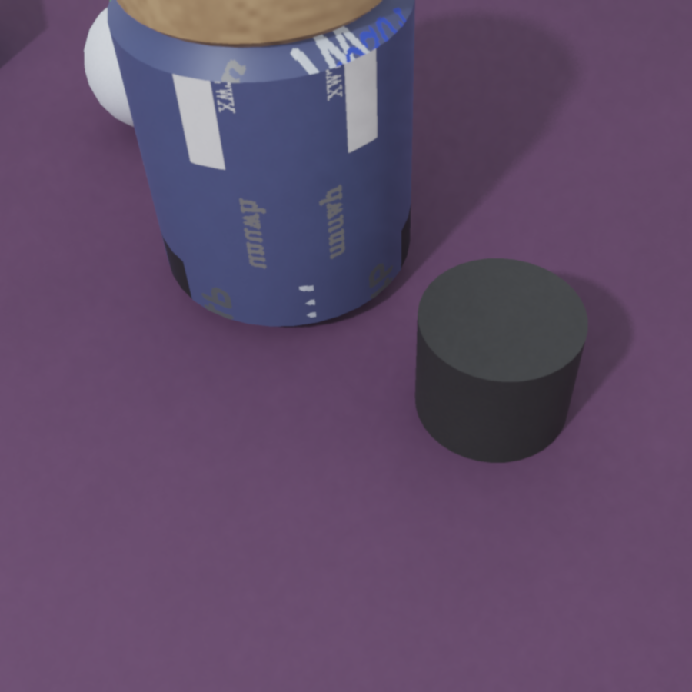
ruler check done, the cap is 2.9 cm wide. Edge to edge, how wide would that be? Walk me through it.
True span = 2.9 cm, as given
Answer: 2.9 cm
